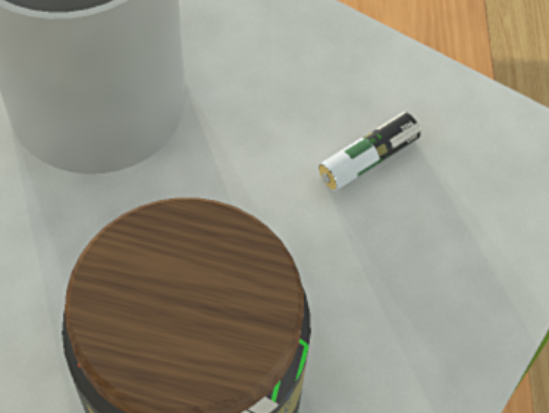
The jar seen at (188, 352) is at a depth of 34.2 centimetres.
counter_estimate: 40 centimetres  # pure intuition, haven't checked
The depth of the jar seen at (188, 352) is 34.2 centimetres.
